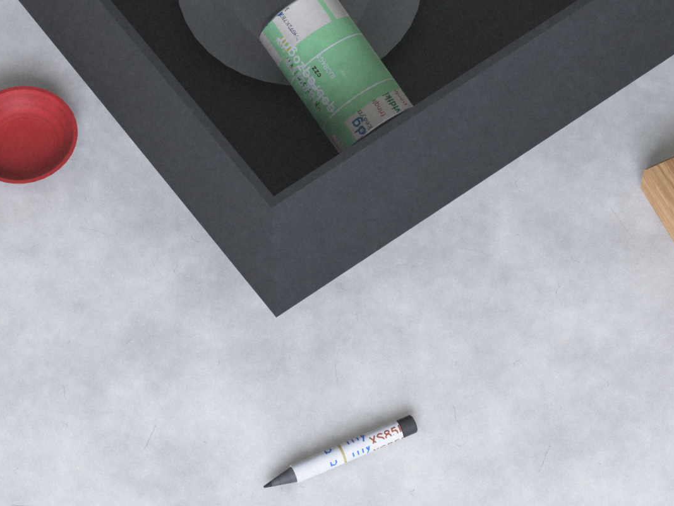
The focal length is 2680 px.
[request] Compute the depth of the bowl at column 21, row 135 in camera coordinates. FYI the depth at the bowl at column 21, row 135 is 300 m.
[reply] I think there's been a mix-up: it looks like 2.06 m, not 300 m.
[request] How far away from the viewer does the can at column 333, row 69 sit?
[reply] Roughly 1.99 m
